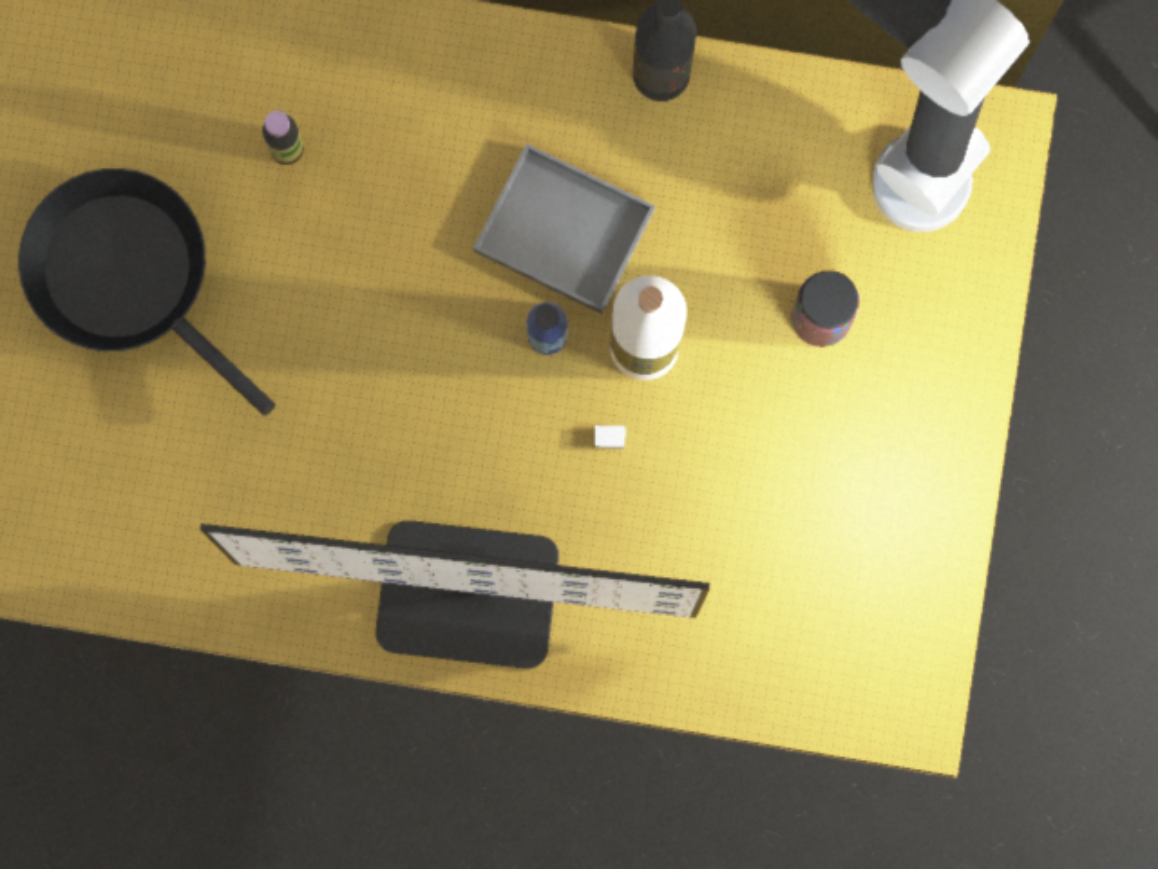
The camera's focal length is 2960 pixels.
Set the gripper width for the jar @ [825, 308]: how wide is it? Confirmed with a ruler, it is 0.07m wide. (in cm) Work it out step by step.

Physical span ≈ 7.0 cm (from the question)
There's nothing to calculate: the width is 7.0 cm.
